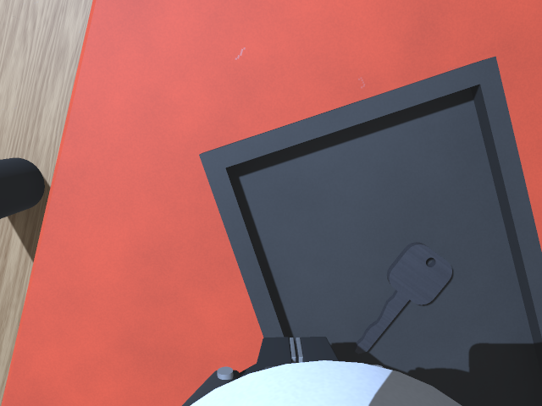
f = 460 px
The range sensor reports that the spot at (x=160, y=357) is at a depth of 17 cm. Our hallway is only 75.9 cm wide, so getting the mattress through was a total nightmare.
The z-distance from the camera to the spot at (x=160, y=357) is 17 cm.
